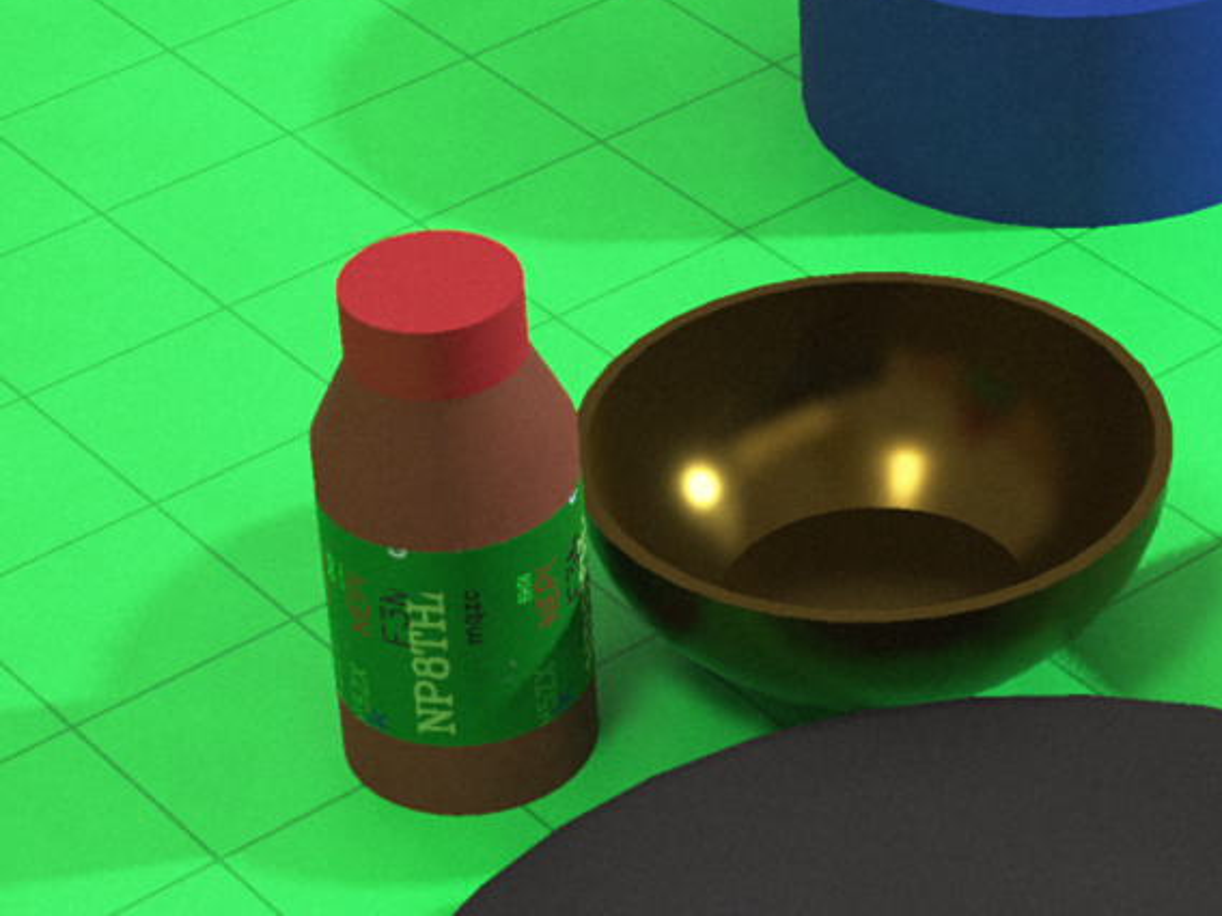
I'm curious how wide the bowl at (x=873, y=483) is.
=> 9.9 cm or so.
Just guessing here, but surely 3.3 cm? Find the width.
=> 9.9 cm, roughly.
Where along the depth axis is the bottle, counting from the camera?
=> 70.9 cm, roughly.
